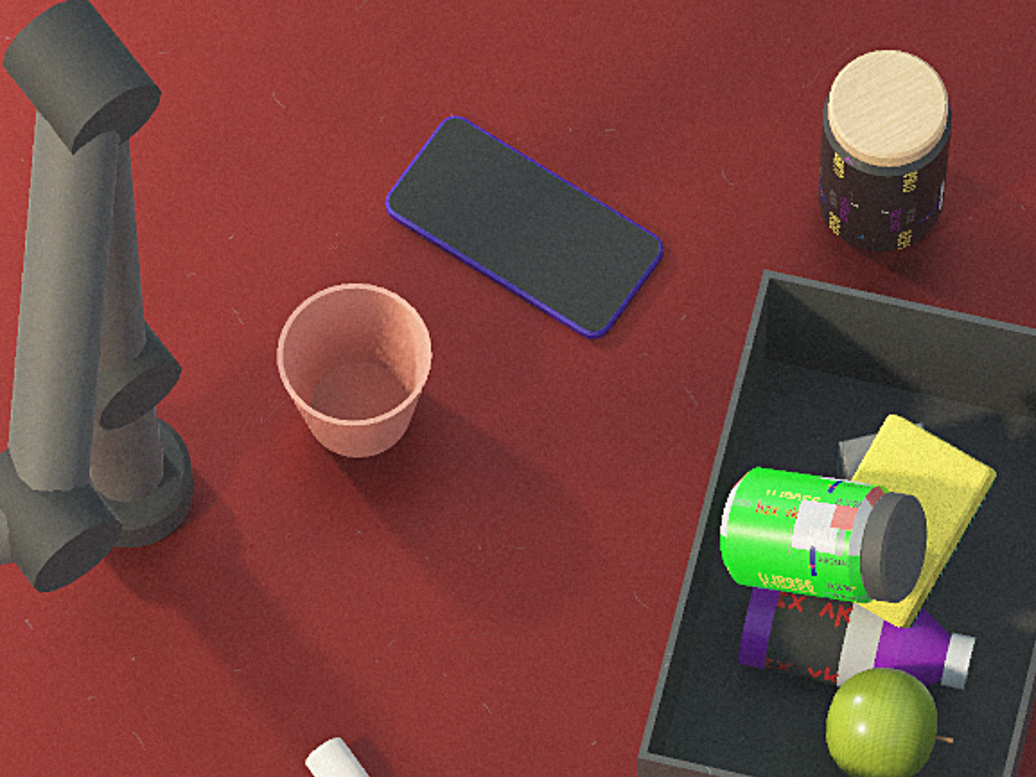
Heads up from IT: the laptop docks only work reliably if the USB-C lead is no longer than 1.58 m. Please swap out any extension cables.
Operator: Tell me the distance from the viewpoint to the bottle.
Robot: about 4.13 m
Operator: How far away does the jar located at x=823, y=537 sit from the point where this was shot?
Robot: about 4.04 m
